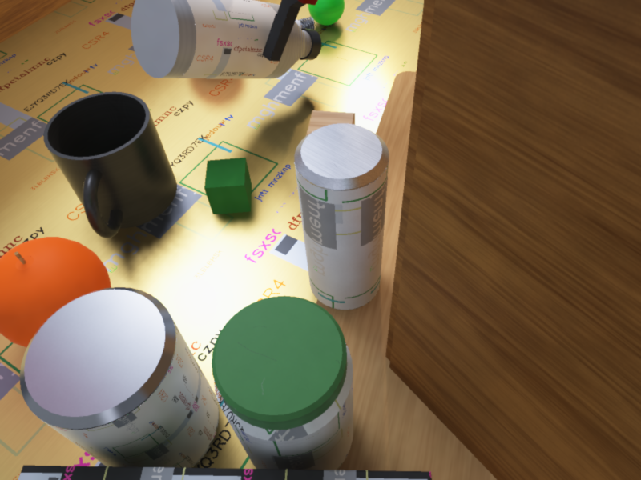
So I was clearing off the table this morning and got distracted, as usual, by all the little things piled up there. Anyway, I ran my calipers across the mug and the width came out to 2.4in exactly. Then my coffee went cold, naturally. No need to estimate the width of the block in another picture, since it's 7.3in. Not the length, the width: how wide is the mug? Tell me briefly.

According to the information above, 2.4in.

